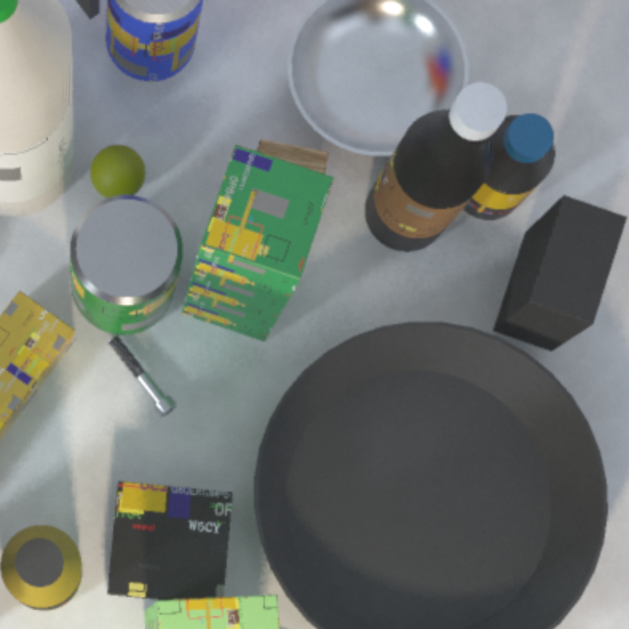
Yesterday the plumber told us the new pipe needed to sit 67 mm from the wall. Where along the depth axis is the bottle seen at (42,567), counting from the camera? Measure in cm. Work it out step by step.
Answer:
Actual span ≈ 5.1 cm
Edges: (0, 568), (80, 568)
Span in pixels = 80 − 0 = 80 px
Focal length ≈ 1650 px
Depth = focal length × actual span ÷ span in pixels = 1650 × 5.1 ÷ 80 = 105.2 cm
